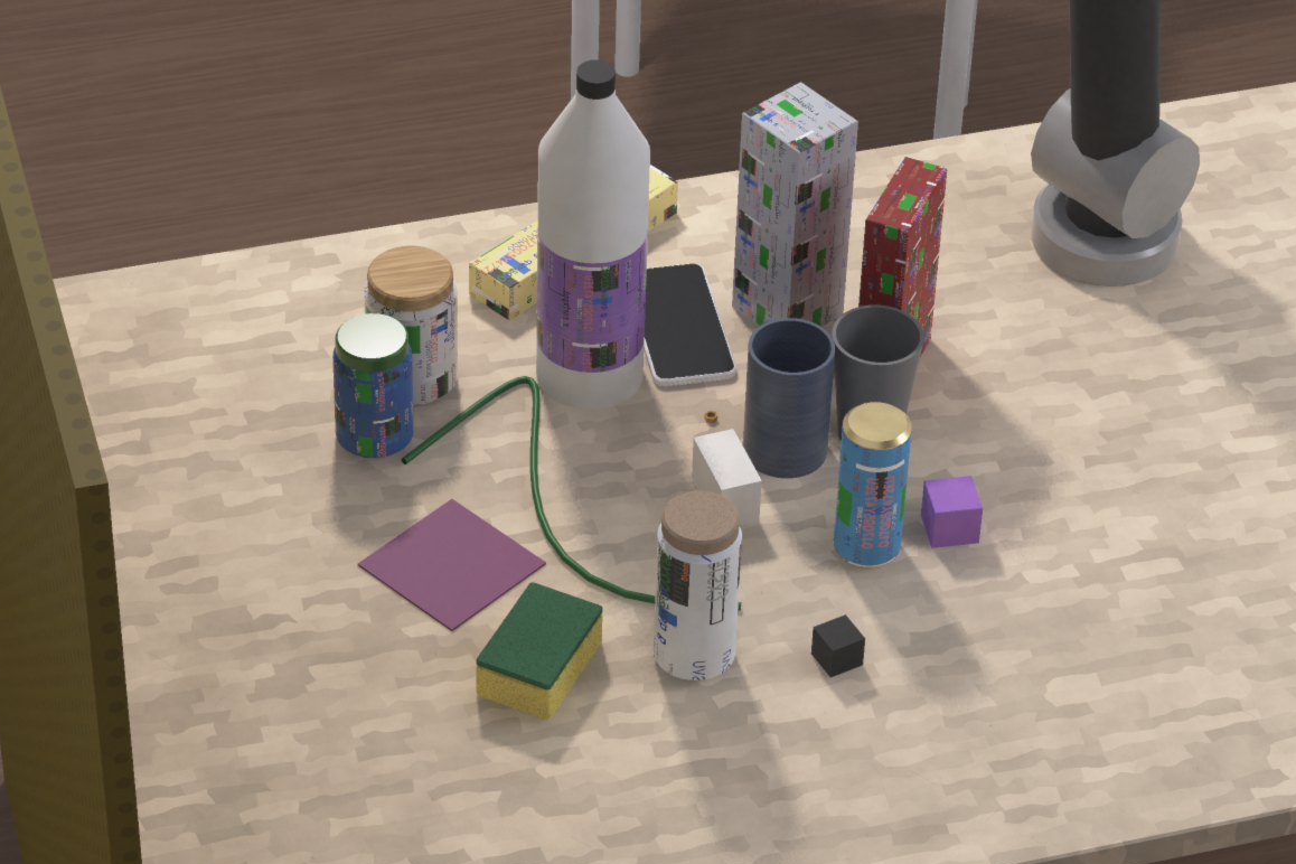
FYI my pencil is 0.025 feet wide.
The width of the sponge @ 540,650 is 0.2 feet.
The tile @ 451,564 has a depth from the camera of 10.2 feet.
